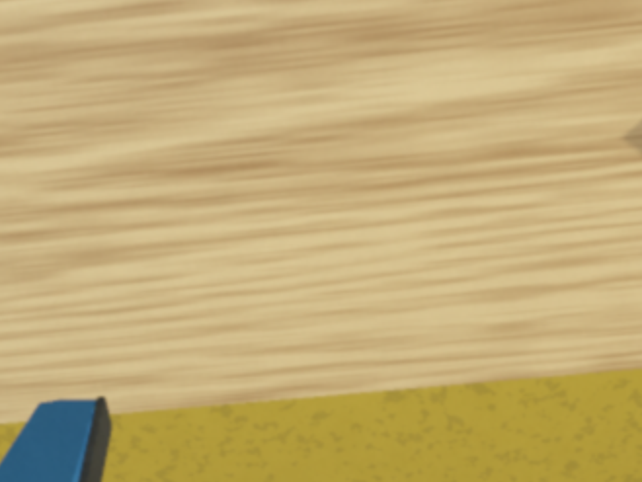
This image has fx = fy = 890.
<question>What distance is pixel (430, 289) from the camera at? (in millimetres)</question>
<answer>approximately 381 mm</answer>
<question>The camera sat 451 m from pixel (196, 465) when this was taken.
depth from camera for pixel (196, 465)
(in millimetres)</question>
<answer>451 m can't be right. It looks like about 451 mm.</answer>
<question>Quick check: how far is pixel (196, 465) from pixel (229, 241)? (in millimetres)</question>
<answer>approximately 146 mm</answer>
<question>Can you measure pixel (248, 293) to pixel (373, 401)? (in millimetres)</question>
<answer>approximately 89 mm</answer>
